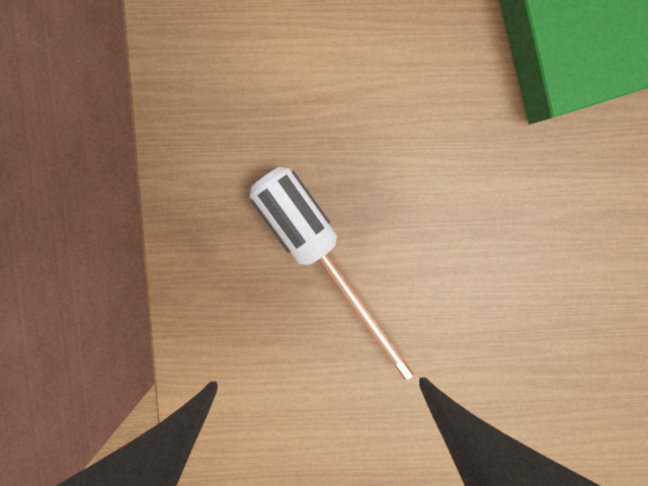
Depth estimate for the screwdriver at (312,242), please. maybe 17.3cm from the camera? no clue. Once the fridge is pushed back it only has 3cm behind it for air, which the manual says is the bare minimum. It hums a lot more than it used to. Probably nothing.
Roughly 19.1cm
